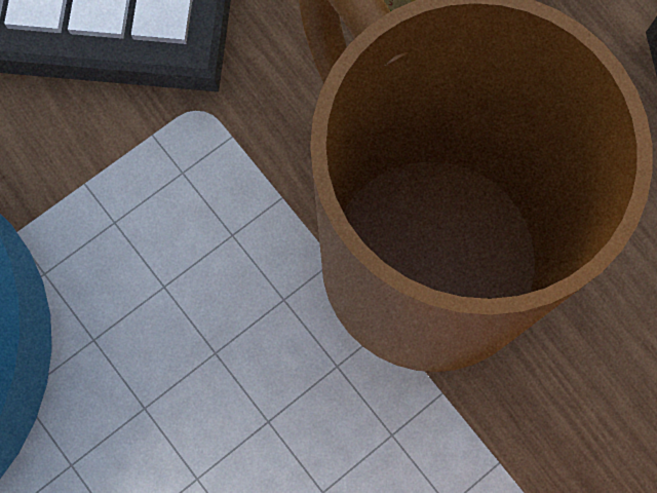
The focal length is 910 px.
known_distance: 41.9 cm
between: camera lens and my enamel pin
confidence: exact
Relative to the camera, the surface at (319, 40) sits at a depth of 24.2 cm.
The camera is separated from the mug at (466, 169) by 27.5 cm.
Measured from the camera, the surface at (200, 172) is 28.1 cm away.
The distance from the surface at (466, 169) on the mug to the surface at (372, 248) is 3.8 cm.
